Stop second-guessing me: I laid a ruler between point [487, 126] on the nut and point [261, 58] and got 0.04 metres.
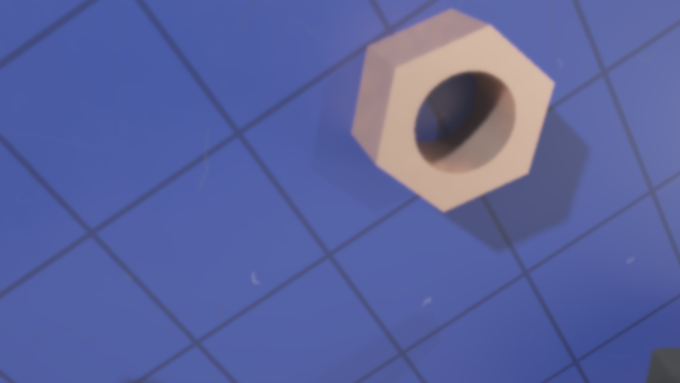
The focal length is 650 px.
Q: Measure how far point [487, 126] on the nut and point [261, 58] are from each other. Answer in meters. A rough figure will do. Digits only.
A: 0.04
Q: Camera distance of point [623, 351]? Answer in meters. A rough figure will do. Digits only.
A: 0.16
